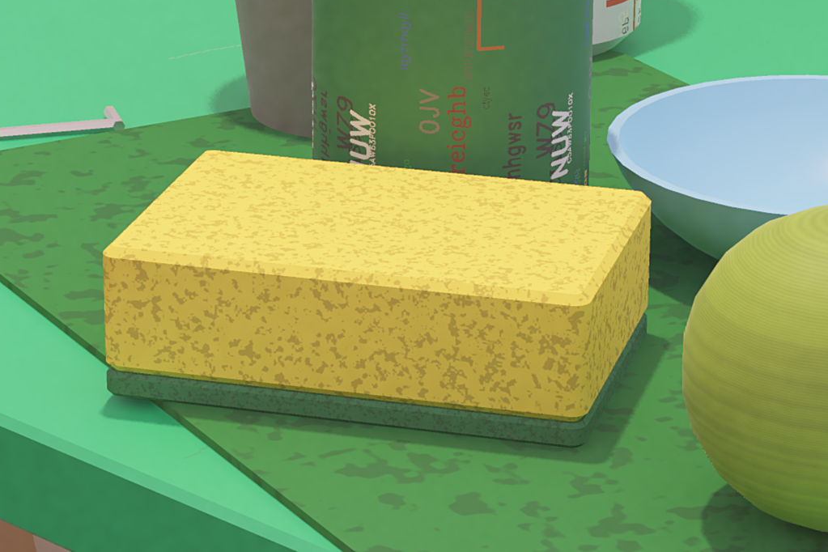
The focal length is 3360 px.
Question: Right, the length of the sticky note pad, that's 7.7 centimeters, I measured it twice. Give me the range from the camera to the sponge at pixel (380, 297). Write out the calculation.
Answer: Physical size ~ 13.3 cm
Endpoints: (103, 271), (646, 323)
Apparent size = sqrt((646 - 103)**2 + (323 - 271)**2) = 545 px
Depth = focal length * physical size / apparent size = 3360 * 13.3 / 545 = 82.0 cm
